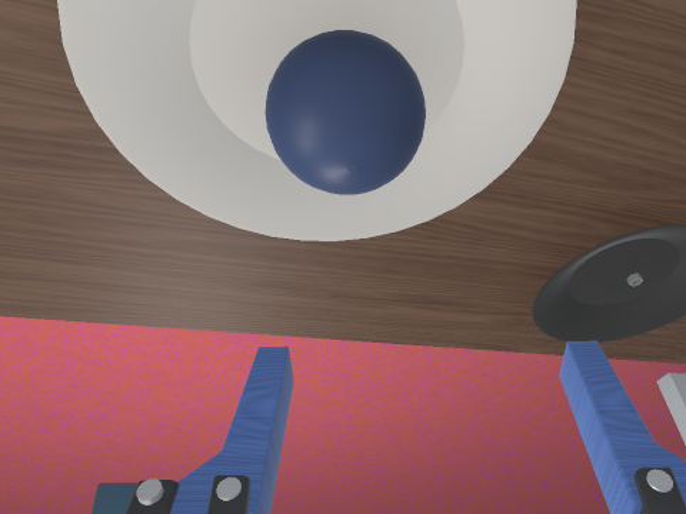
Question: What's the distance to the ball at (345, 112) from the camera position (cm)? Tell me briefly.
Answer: The ball at (345, 112) sits 20.5 centimeters from the camera.

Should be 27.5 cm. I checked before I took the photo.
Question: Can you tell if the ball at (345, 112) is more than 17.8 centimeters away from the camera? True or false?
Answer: True

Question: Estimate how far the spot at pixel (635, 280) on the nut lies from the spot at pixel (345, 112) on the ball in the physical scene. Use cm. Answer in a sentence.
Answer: Measured point to point, the spot at pixel (345, 112) on the ball and the spot at pixel (635, 280) on the nut are 42.1 centimeters apart.

